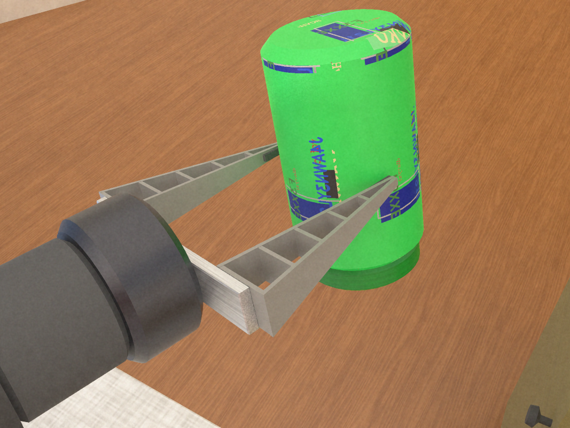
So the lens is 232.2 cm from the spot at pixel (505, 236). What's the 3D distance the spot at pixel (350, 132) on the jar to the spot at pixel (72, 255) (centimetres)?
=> 20
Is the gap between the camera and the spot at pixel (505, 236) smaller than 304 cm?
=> yep
